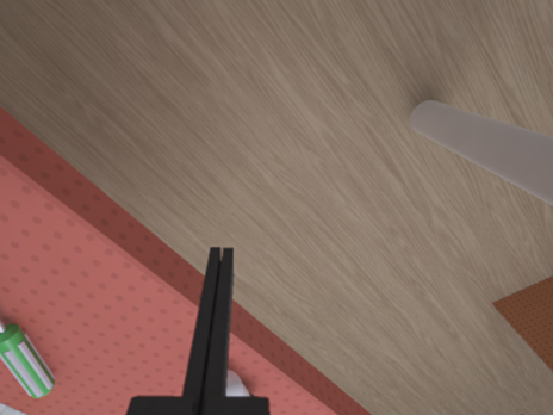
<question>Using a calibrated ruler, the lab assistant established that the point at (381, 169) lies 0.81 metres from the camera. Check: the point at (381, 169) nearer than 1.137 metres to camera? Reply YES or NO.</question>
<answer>YES.</answer>
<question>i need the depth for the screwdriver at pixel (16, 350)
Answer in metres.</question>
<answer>0.126 metres.</answer>
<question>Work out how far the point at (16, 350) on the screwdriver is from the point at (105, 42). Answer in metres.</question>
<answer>0.714 metres.</answer>
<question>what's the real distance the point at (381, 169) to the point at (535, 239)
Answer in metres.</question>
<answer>0.526 metres.</answer>
